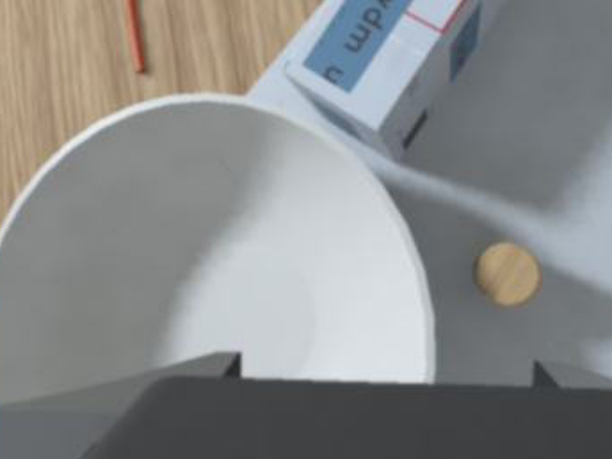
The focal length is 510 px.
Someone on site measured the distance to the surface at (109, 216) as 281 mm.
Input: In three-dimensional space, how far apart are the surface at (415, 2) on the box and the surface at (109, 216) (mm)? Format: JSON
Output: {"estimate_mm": 189}
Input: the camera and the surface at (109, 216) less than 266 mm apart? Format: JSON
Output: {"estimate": false}
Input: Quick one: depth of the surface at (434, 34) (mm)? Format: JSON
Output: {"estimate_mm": 196}
